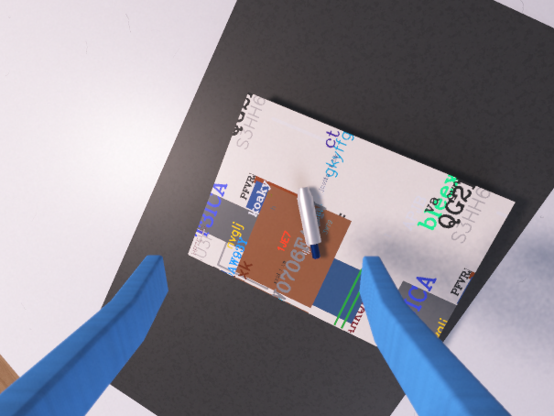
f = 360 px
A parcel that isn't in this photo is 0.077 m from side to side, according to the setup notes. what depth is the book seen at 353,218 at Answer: 0.241 m.
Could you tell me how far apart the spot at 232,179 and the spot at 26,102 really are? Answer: 0.199 m.
